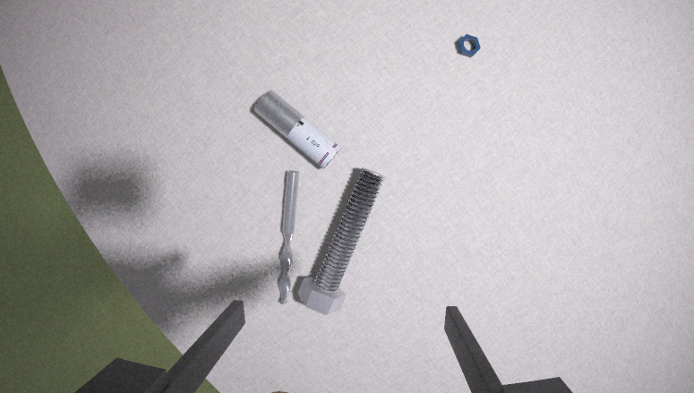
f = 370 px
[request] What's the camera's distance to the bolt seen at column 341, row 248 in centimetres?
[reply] 27.1 cm
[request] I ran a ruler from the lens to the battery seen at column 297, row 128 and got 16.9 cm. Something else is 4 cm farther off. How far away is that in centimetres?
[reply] 20.9 cm
